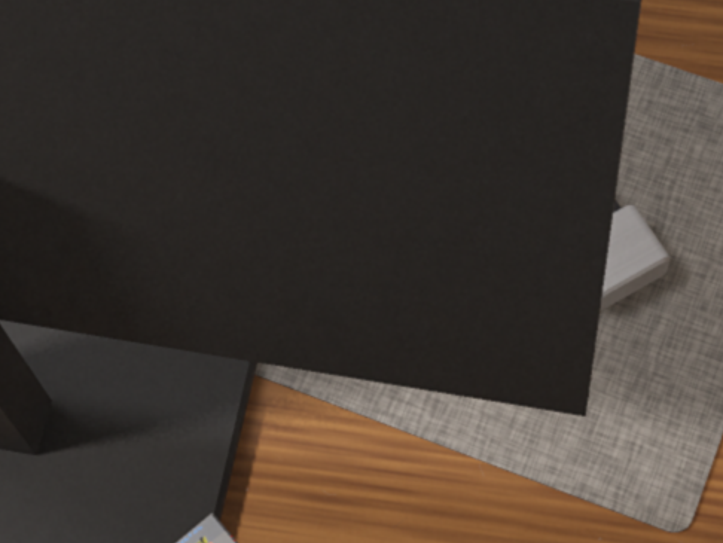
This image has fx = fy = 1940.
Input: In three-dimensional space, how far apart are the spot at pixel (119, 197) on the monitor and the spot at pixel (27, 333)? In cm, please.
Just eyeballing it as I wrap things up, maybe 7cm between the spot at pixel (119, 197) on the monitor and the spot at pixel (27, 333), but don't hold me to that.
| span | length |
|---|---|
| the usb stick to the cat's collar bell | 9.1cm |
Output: Approximately 26.1cm
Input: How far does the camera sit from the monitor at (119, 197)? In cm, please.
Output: Approximately 61.9cm
